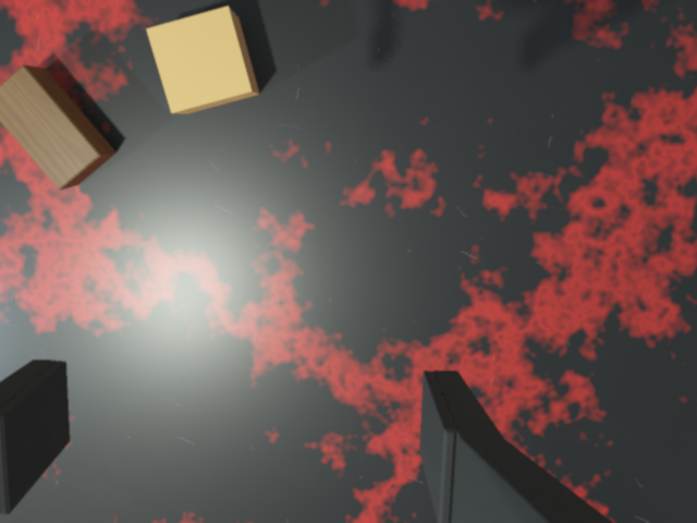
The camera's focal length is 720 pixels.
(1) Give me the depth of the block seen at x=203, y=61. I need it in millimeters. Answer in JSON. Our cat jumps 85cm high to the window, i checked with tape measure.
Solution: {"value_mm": 374}
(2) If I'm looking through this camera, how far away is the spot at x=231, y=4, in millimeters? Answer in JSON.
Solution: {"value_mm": 410}
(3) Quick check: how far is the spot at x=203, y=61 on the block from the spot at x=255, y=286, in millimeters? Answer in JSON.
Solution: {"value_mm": 138}
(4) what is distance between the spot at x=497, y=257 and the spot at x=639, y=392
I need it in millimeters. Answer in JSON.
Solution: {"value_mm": 128}
